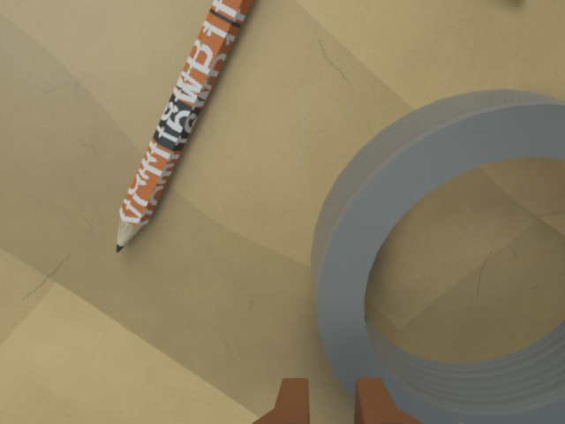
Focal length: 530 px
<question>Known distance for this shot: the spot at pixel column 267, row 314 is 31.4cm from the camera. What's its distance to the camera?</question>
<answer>31.4cm</answer>
